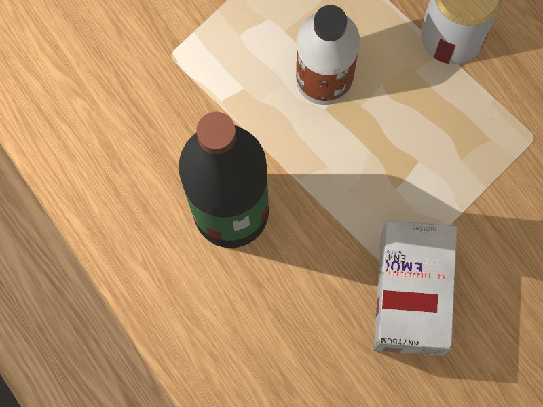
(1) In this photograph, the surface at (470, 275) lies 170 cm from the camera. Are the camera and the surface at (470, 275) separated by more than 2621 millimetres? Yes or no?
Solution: No.
